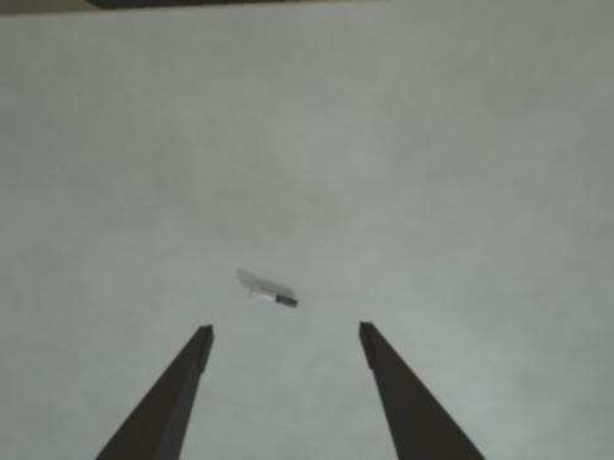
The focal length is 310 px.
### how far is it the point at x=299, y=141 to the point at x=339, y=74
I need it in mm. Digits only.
50

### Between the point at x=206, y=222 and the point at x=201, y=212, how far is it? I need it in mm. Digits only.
9

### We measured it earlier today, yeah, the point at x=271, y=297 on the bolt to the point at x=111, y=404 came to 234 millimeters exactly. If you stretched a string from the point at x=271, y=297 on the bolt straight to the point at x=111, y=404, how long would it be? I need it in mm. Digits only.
234

